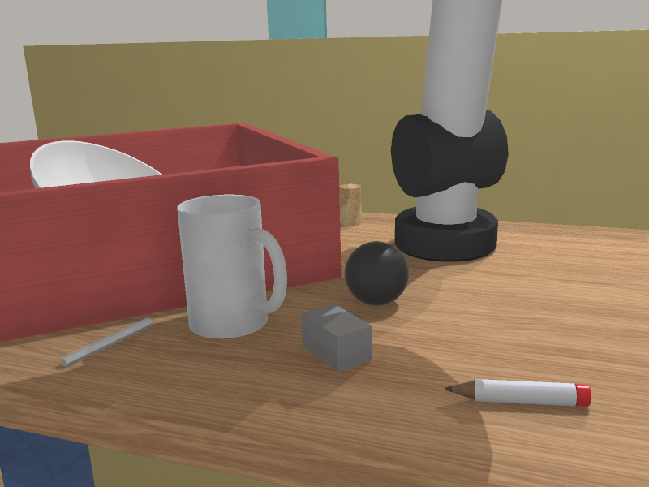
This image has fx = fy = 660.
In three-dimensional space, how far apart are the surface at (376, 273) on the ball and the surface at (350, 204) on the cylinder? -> It's about 0.271m.
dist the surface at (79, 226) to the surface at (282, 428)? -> They're about 0.252m apart.
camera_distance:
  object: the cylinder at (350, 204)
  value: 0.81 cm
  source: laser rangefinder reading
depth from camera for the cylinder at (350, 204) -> Roughly 0.814m. The 0.81 cm figure must have the wrong number or unit.
